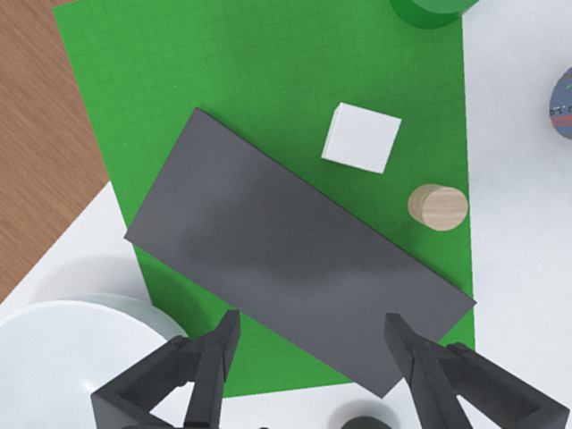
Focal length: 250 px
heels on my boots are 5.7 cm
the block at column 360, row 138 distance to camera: 15.6 cm
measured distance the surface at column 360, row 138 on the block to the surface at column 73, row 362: 30.4 cm
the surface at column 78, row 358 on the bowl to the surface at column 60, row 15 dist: 27.4 cm
